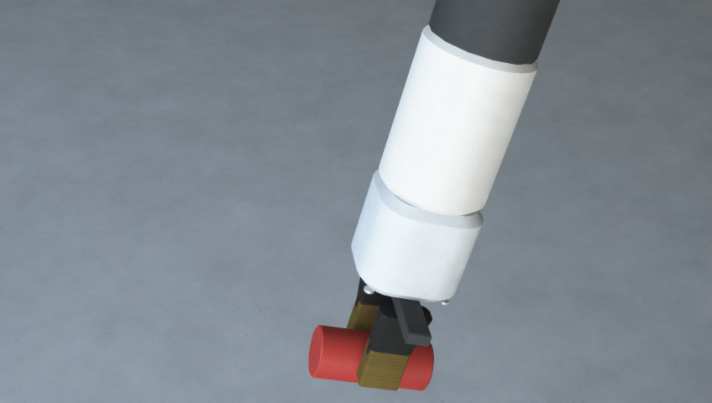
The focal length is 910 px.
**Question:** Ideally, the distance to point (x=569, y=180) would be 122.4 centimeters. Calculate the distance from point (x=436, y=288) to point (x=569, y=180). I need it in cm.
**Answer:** 67 centimeters

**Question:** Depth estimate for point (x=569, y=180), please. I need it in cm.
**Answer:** 104.8 centimeters

